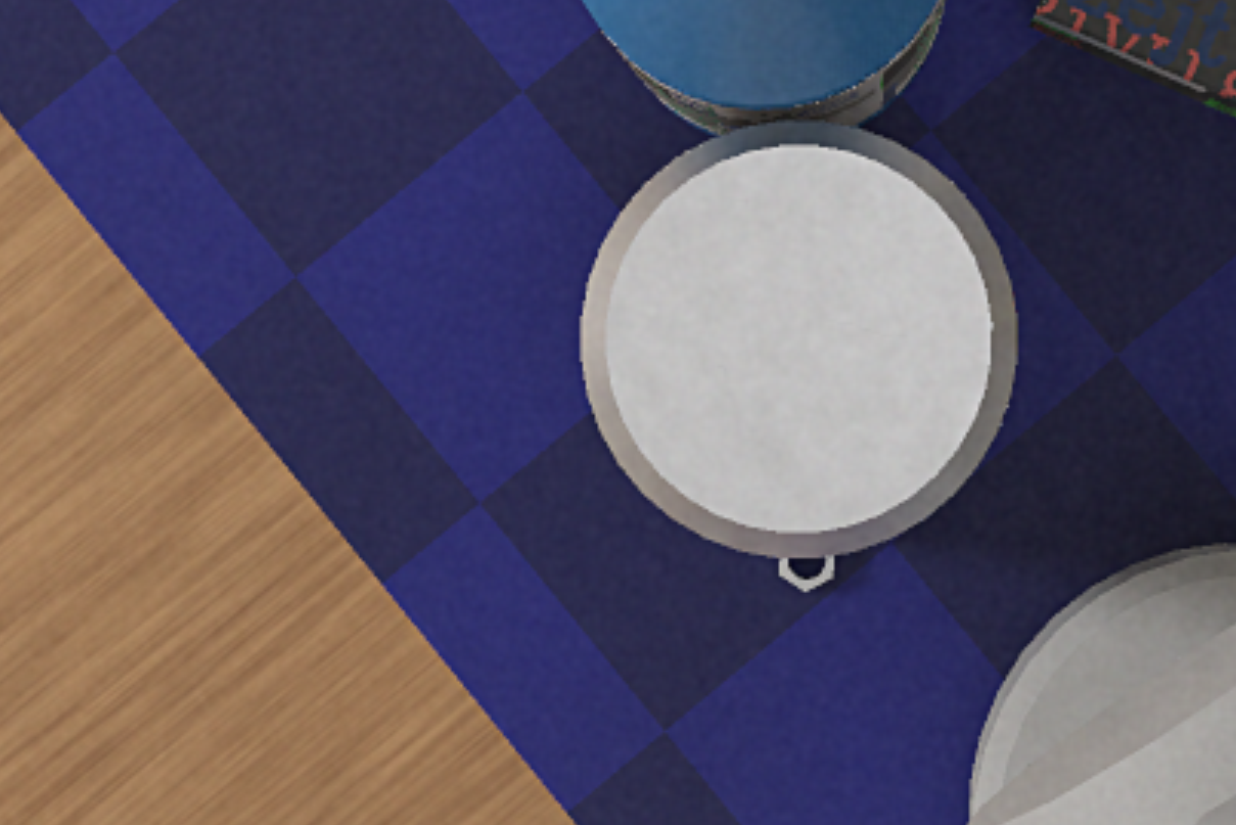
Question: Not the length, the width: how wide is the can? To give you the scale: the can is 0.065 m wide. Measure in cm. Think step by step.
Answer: Actual size ≈ 6.5 cm (your figure)
So the width is 6.5 cm.
